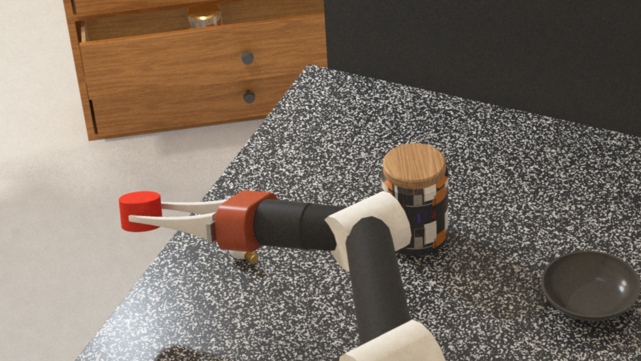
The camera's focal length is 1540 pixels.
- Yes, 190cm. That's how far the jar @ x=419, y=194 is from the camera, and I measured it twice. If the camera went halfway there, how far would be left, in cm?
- That comes to 95cm.
